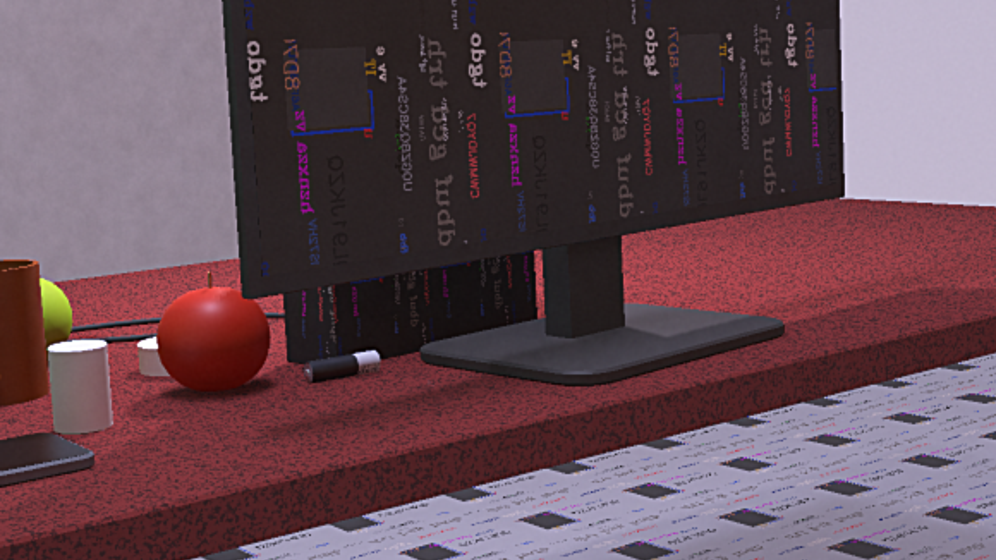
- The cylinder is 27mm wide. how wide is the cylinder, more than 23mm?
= yes
